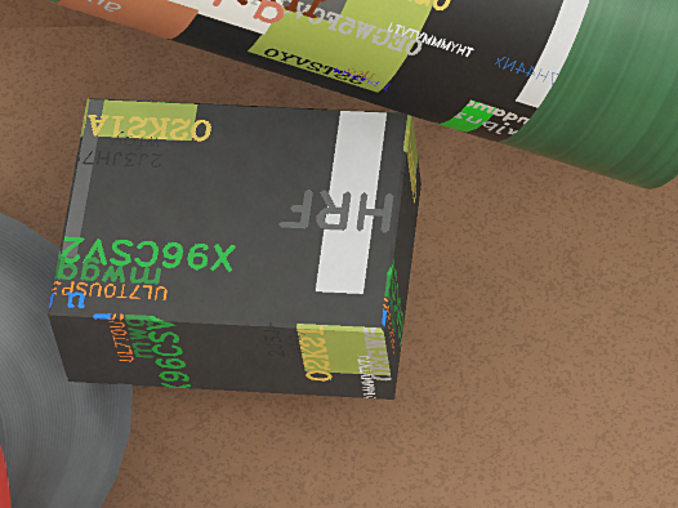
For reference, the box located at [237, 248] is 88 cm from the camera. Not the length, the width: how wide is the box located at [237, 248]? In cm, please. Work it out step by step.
Depth = 88.0 cm (as stated)
Endpoints: (62, 237), (411, 257)
Size in pixels = sqrt((411 - 62)**2 + (257 - 237)**2) = 350 px
Focal length ~ 3730 px
Physical size = depth * size in pixels / focal length = 88.0 * 350 / 3730 = 8.3 cm
